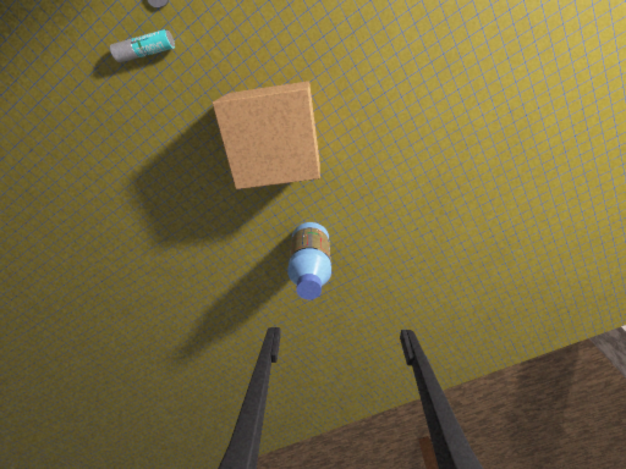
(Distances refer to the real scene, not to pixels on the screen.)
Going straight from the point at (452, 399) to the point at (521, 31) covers 181.9 centimetres.
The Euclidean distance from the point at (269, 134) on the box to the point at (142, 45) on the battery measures 16.8 centimetres.
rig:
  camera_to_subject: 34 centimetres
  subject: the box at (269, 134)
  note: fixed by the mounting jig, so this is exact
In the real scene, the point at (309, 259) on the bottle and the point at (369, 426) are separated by 182.4 centimetres, point to point.
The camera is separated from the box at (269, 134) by 34 centimetres.
